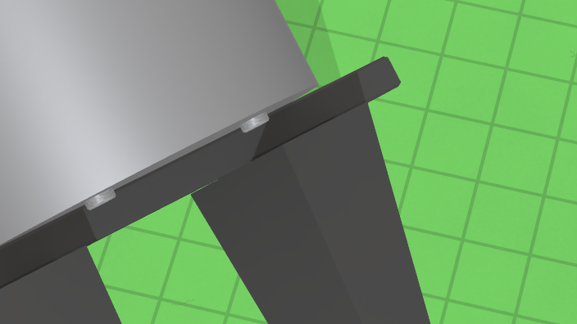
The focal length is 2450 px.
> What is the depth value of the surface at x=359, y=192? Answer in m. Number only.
0.412
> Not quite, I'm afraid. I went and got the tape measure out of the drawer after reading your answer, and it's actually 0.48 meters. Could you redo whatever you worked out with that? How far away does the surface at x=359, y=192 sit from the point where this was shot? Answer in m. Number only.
0.48
